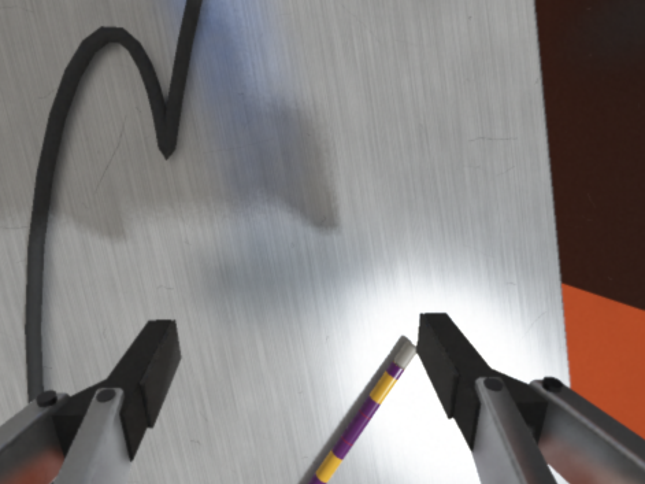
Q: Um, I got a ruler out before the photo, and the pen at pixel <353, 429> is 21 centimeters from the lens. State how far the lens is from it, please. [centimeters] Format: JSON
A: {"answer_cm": 21}
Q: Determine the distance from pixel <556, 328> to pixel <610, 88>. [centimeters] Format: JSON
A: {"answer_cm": 46.5}
